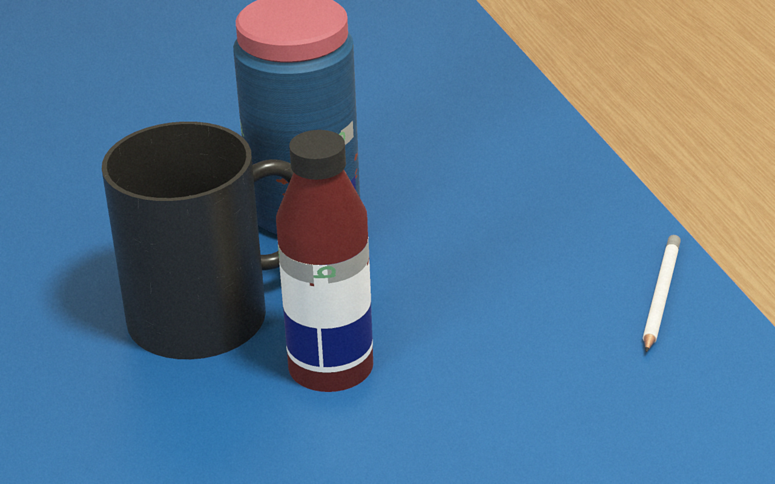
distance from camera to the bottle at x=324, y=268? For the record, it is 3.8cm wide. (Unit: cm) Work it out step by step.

Physical size ~ 3.8 cm (from the question)
Endpoints: (280, 263), (369, 258)
Size in the image = sqrt((369 - 280)**2 + (263 - 258)**2) = 89 px
Focal length ~ 1520 px
Depth = focal length * physical size / size in the image = 1520 * 3.8 / 89 = 64.9 cm
